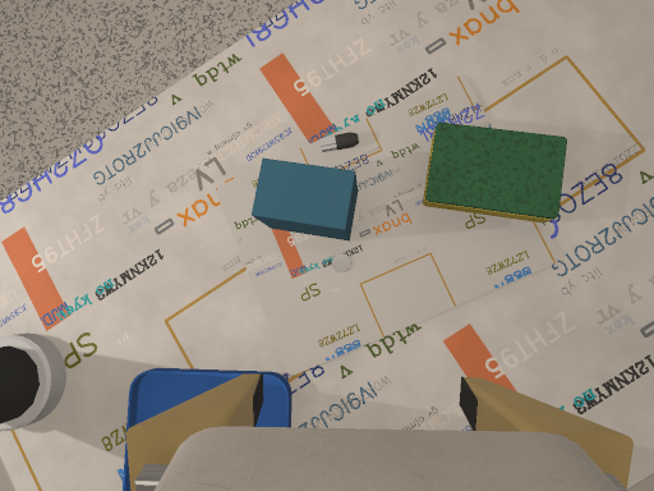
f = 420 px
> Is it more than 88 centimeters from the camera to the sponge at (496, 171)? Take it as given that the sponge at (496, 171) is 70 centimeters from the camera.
Nope
